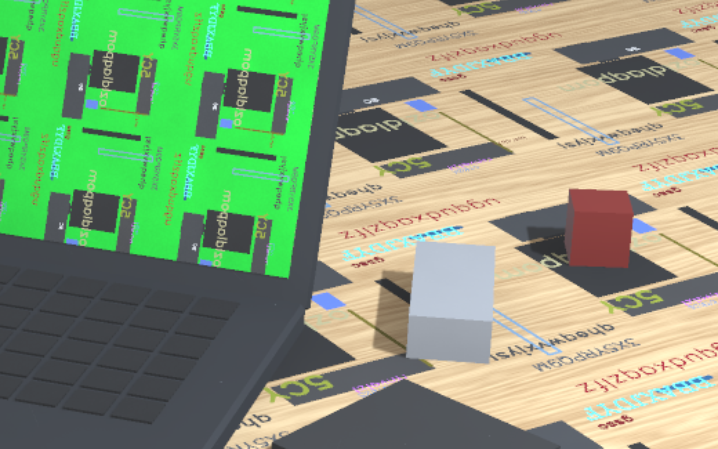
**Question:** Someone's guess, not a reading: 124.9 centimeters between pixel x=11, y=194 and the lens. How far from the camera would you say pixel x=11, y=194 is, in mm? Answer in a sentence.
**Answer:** Pixel x=11, y=194 is at a depth of 1116 millimetres.

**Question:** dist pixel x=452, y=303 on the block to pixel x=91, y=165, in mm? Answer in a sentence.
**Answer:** The vector from pixel x=452, y=303 on the block to pixel x=91, y=165 has a length of 162 millimetres.

